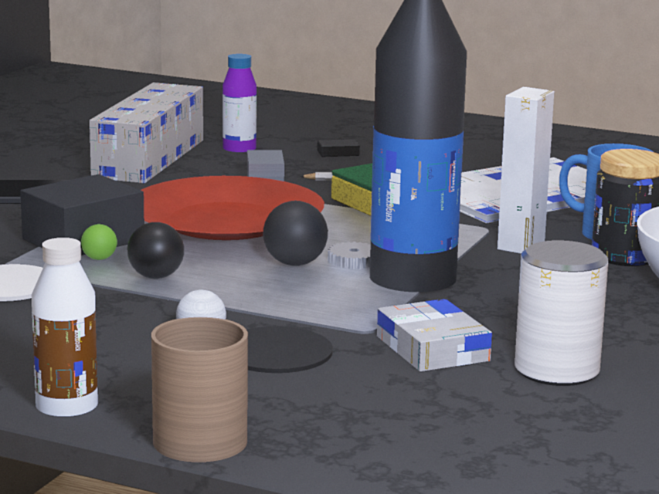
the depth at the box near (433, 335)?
Depth: 1.46 m.
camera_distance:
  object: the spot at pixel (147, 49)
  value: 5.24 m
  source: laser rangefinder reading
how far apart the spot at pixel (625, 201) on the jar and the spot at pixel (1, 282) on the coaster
0.63 m
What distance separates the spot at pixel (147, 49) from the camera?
The camera is 5.24 m from the spot at pixel (147, 49).
